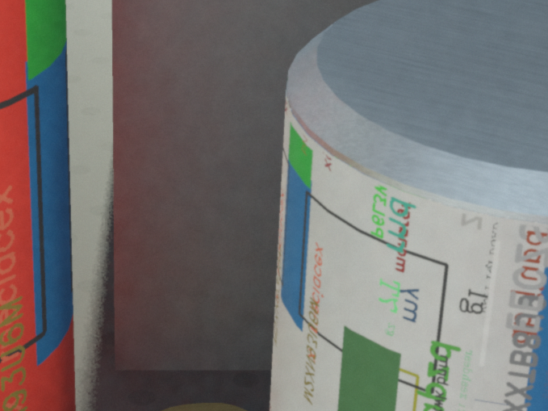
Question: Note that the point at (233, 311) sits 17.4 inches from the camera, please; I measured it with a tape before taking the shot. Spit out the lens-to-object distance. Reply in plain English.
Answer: Depth: 17.4 inches.

